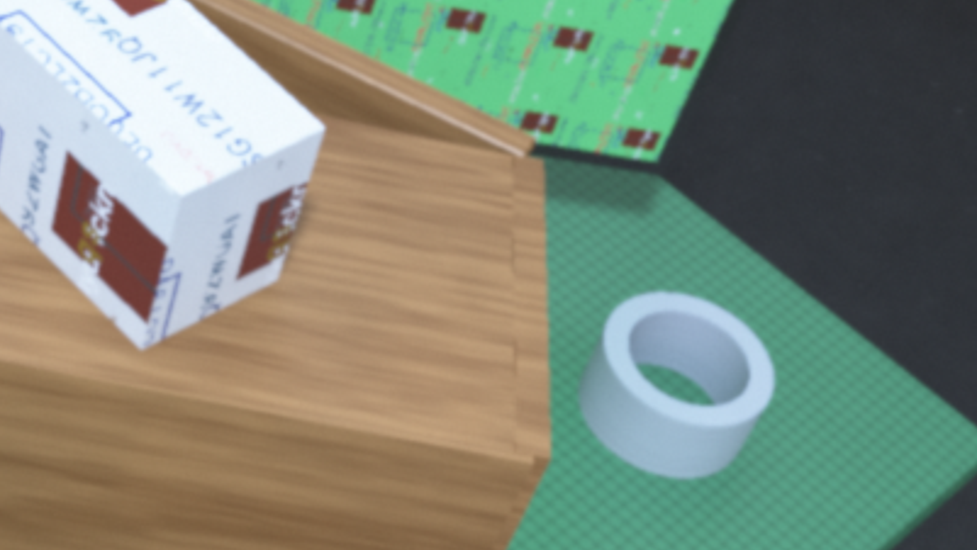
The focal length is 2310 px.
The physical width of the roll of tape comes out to 0.103 m.
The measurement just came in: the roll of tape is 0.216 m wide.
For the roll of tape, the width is 0.216 m.
